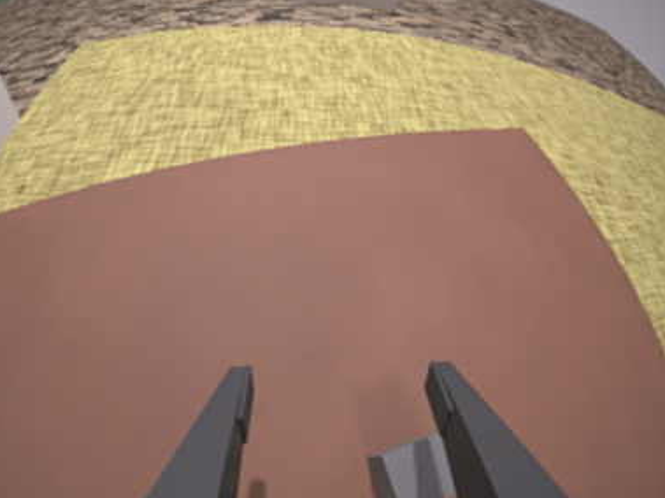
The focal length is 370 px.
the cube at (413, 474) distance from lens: 12.5 centimeters
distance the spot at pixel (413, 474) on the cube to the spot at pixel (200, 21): 226.8 centimeters
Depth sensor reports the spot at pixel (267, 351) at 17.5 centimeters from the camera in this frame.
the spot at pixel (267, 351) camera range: 17.5 centimeters
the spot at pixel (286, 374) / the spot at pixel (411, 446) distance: 6.9 centimeters
